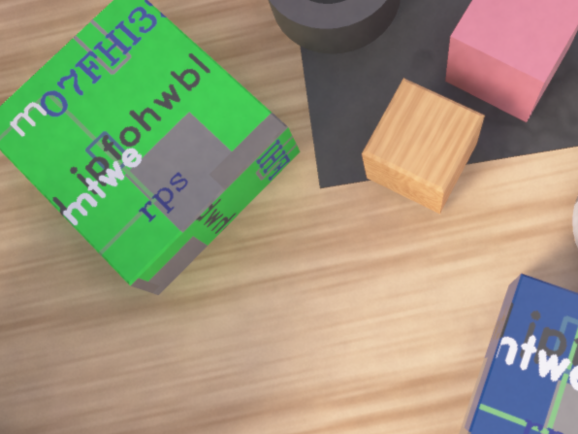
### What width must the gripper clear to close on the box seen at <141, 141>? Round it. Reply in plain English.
9 cm or so.

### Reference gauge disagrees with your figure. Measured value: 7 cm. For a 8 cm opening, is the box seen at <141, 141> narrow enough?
Yes

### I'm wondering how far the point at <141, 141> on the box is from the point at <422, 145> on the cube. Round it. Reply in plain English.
8 cm

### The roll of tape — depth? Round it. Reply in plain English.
Depth: 20 cm.

